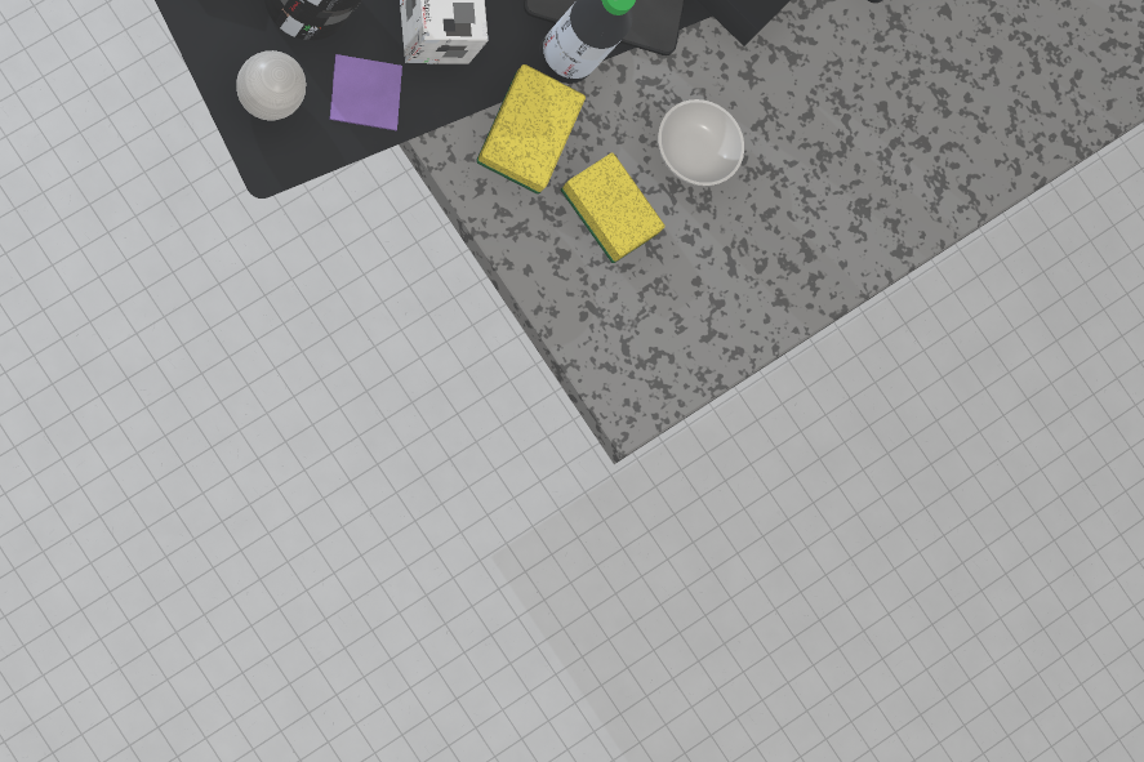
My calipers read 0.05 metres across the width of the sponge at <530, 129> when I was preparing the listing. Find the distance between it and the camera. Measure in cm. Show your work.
Actual span ≈ 5.0 cm (from the question)
Edges: (497, 113), (564, 144)
Span in pixels = √((564 - 497)² + (144 - 113)²) = 74 px
Focal length ≈ 4500 px
Distance from the camera = focal length × actual span / span in pixels = 4500 × 5.0 / 74 = 304.1 cm
